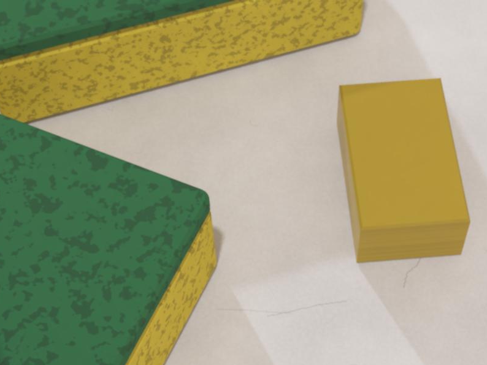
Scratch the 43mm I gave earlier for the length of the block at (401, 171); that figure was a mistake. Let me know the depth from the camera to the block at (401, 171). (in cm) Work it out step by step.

True size ≈ 5.1 cm
Edges: (390, 81), (415, 257)
Size in the image = sqrt((415 - 390)^2 + (257 - 81)^2) = 178 px
Focal length ≈ 1090 px
Depth = focal length * true size / size in the image = 1090 * 5.1 / 178 = 31.2 cm
